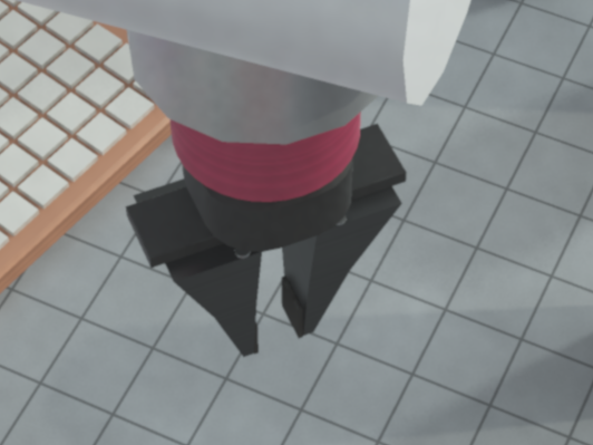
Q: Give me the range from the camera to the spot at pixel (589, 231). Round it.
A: 81 centimetres.
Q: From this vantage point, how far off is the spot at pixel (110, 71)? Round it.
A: 85 centimetres.
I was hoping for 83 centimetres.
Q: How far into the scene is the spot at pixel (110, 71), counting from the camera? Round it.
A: 85 centimetres.
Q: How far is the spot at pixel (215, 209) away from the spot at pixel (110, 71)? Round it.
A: 29 centimetres.
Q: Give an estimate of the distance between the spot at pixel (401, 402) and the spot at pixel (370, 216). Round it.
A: 18 centimetres.
